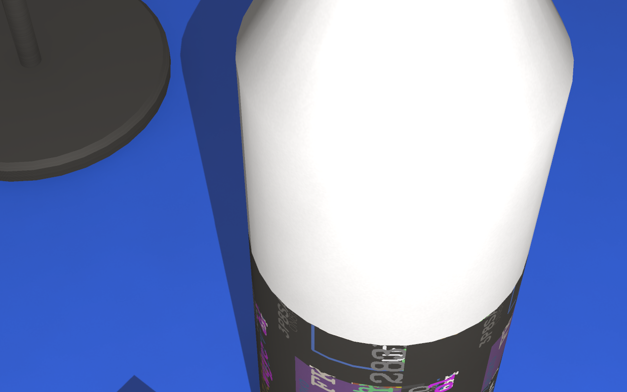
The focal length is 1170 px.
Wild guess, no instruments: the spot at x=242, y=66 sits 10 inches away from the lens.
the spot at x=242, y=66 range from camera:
12 inches
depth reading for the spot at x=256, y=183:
13 inches
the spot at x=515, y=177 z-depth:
12 inches
